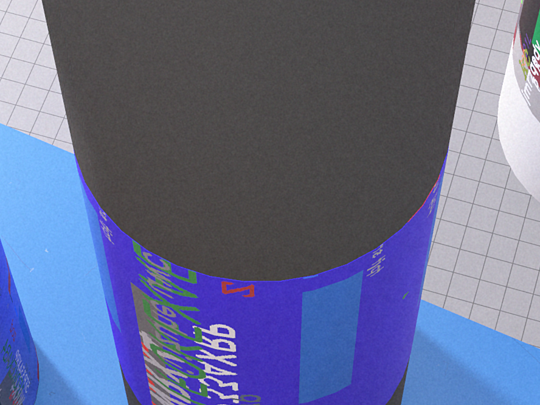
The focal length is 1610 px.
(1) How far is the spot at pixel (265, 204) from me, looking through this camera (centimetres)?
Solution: 32.2
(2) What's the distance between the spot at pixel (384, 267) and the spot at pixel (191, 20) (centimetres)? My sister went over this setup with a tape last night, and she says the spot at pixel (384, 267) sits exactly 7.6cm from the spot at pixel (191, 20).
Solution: 7.6
